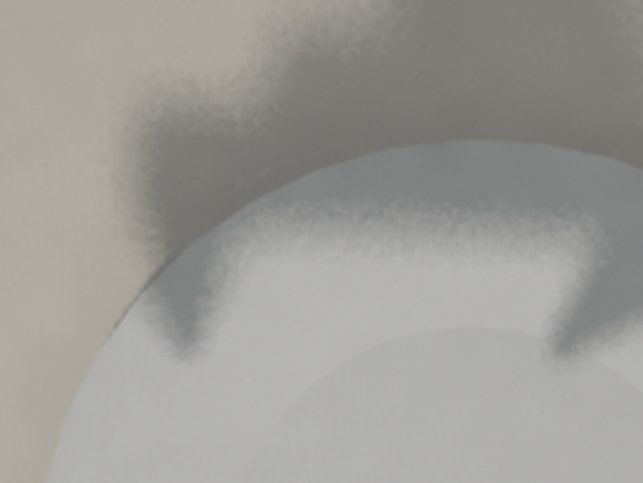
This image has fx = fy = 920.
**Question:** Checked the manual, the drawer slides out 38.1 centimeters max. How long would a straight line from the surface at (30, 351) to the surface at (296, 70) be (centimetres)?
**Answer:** It's about 13.3 centimeters.

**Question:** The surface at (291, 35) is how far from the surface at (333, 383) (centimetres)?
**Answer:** Close to 12.5 centimeters.

